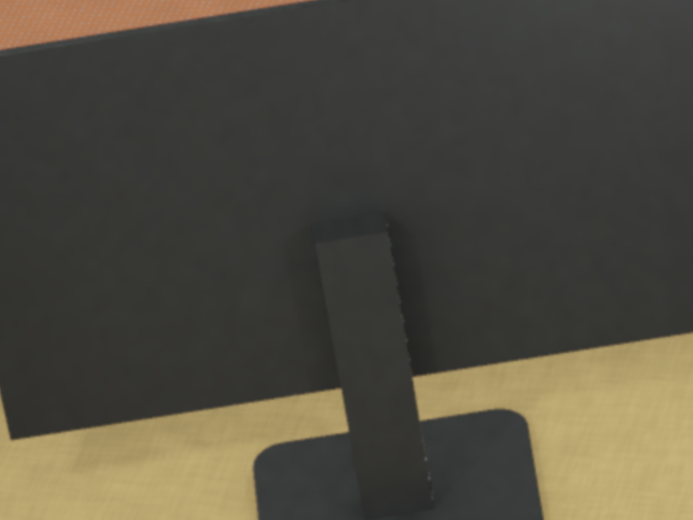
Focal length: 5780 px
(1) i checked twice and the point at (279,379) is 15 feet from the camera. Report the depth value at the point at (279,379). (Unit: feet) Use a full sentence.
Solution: The z-distance from the camera to the point at (279,379) is 15 feet.
